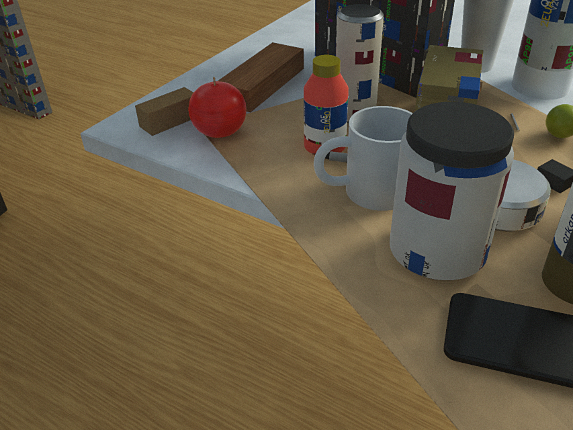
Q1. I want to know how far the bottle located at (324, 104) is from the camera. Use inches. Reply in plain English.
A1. The distance between the lens and the bottle located at (324, 104) is 24.8 in.

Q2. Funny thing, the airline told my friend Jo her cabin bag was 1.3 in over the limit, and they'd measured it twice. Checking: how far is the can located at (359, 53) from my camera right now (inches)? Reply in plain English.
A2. Along the camera's viewing axis, the can located at (359, 53) is 26.1 in out.

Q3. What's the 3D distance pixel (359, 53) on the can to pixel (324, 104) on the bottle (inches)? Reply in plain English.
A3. Pixel (359, 53) on the can and pixel (324, 104) on the bottle are 3.4 in apart.

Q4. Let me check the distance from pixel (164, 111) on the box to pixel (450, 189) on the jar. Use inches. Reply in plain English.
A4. The direct distance between pixel (164, 111) on the box and pixel (450, 189) on the jar works out to 15.8 in.

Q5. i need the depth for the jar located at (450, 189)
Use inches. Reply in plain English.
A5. The range from the camera to the jar located at (450, 189) is 17.4 in.

